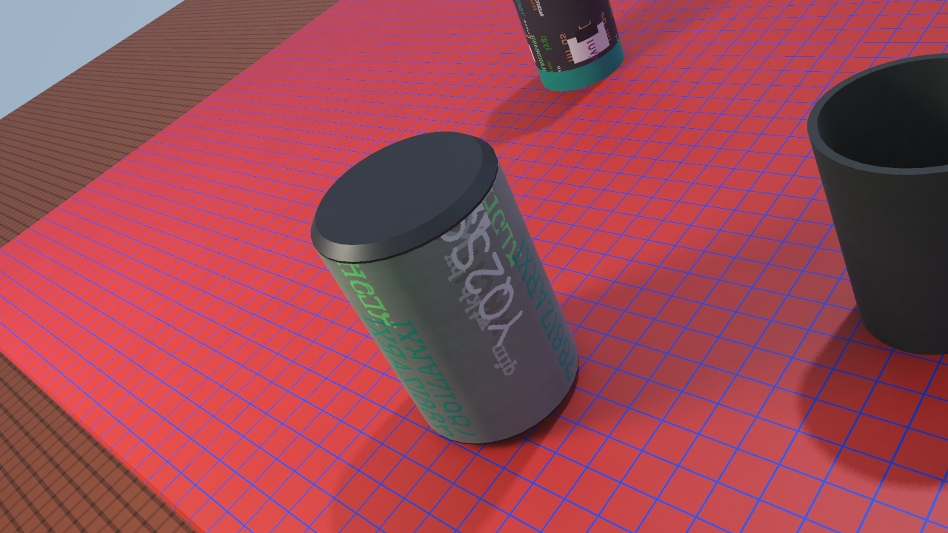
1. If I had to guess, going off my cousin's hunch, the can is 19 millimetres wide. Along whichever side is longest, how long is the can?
around 125 millimetres
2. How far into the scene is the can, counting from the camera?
Maybe 265 millimetres.
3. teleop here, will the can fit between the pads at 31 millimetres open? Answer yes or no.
No
